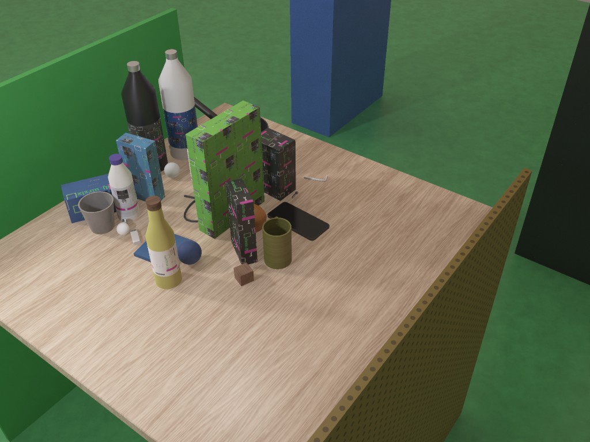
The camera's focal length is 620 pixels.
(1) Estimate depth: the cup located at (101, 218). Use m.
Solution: About 1.5 meters.
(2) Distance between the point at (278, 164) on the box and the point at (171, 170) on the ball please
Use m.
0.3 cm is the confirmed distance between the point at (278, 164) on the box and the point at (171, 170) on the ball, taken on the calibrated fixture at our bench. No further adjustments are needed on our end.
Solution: I think there's been a mix-up: it looks like 0.3 meters, not 0.3 cm.
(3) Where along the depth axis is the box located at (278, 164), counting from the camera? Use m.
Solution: About 1.6 meters.
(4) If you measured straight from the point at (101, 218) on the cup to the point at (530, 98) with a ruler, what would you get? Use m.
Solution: About 3.1 meters.
